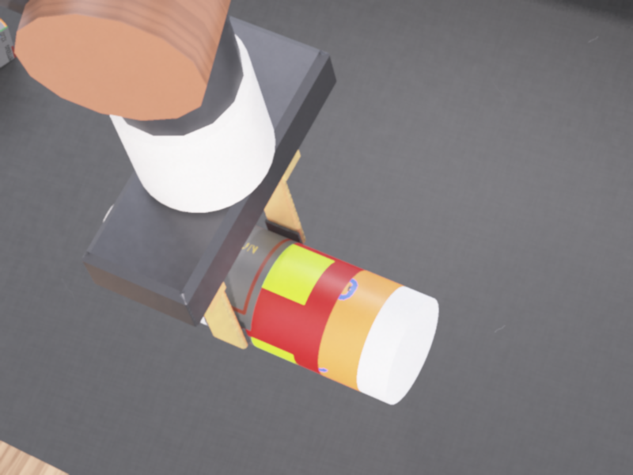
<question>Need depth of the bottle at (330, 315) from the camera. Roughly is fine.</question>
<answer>Its depth is about 40 inches.</answer>
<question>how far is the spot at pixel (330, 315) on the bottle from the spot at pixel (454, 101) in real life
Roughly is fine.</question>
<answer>The distance is about 15 inches.</answer>
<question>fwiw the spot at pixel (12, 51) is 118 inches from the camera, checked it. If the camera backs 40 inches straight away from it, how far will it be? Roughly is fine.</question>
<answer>That comes to 158 inches.</answer>
